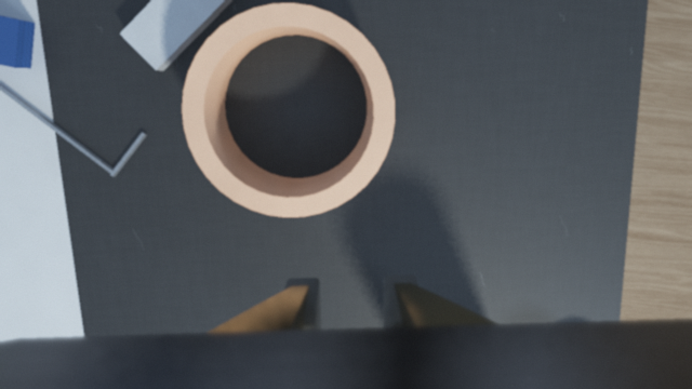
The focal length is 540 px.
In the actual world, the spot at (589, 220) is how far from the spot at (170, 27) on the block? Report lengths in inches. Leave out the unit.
9.8
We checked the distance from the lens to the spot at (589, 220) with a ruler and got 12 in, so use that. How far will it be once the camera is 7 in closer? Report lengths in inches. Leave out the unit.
5
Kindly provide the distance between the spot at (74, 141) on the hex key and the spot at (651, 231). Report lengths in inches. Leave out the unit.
44.4
